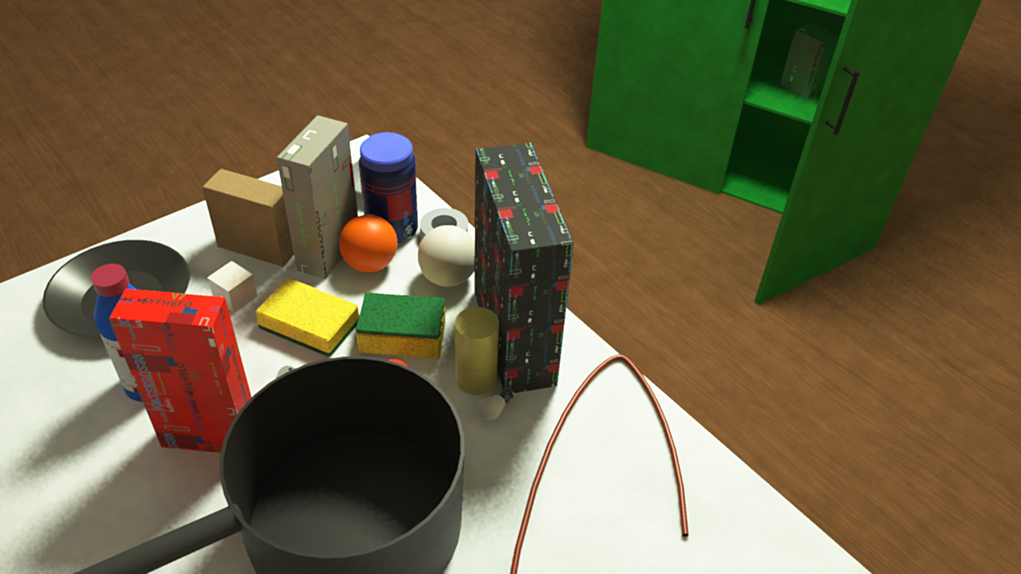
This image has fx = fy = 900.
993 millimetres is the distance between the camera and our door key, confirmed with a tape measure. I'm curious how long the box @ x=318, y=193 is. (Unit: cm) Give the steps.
Distance from the camera ≈ 101.0 cm
Endpoints: (310, 123), (327, 276)
Size in the image = √((327 - 310)² + (276 - 123)²) = 154 px
Real size = distance from the camera · size in the image / focal length = 101.0 · 154 / 900 = 17.3 cm
